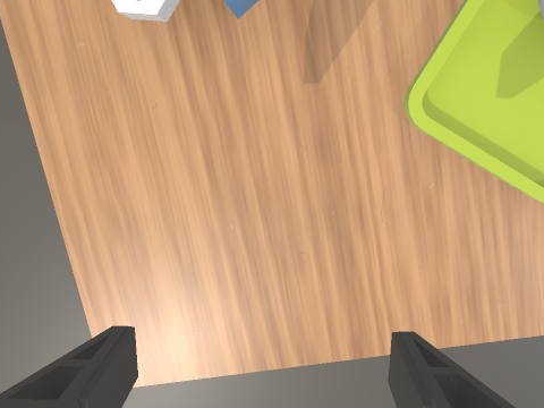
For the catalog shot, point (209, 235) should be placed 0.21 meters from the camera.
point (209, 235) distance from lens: 0.249 meters
